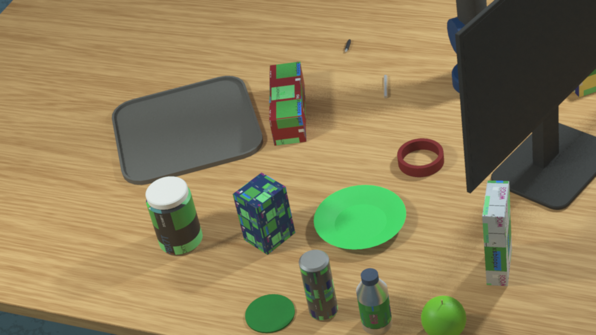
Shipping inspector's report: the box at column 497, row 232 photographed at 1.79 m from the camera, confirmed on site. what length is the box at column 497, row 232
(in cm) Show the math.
Depth = 179.0 cm (from the question)
Endpoints: (494, 181), (499, 285)
Size in the image = sqrt((499 - 494)^2 + (285 - 181)^2) = 104 px
Focal length ≈ 1170 px
Physical size = depth * size in the image / focal length = 179.0 * 104 / 1170 = 15.9 cm
